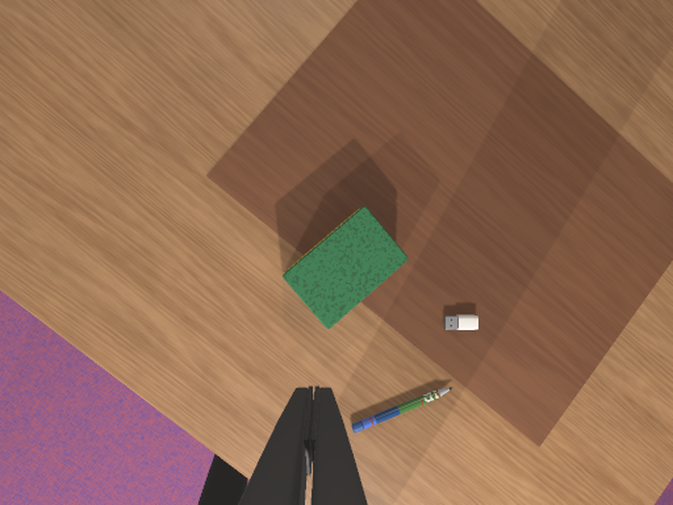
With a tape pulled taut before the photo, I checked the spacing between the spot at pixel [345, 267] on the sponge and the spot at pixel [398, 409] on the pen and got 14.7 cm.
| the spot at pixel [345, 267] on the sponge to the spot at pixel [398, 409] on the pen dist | 14.7 cm |
